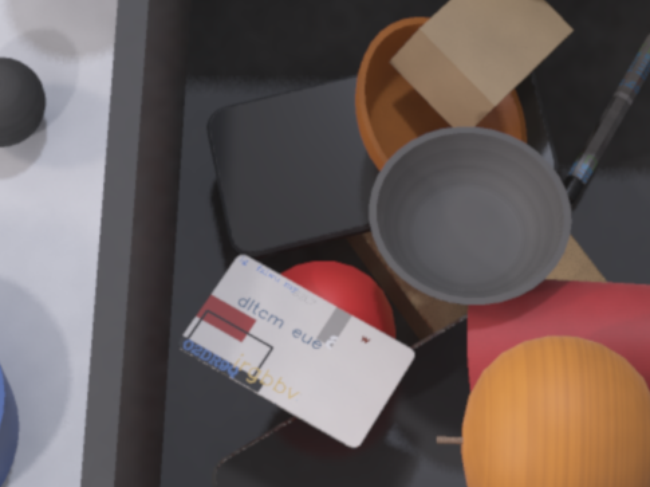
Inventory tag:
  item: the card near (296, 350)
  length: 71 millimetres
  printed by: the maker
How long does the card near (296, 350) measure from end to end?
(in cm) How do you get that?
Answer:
Real size ≈ 7.1 cm, as given
No estimate is needed, so the answer is 7.1 cm.
